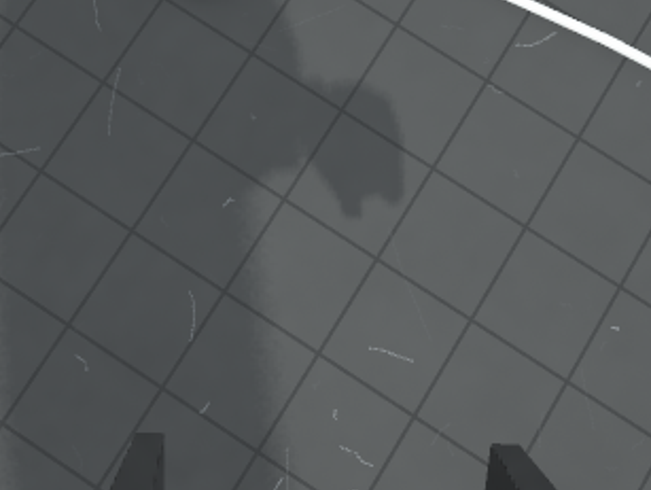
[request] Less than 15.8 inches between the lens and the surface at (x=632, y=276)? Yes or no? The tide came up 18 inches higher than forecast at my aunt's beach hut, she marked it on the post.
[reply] yes
